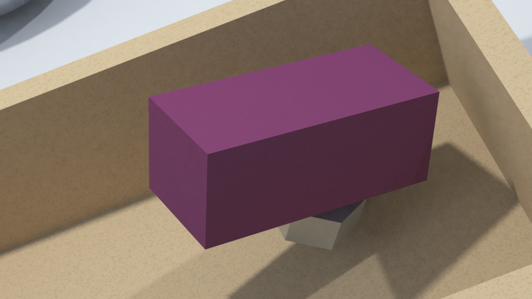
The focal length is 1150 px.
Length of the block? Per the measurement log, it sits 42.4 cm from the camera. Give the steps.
Distance = 42.4 cm (from the question)
Edges: (149, 179), (436, 111)
Size in the image = √((436 − 149)² + (179 − 111)²) = 295 px
Real size = distance × size in the image / focal length = 42.4 × 295 / 1150 = 10.9 cm
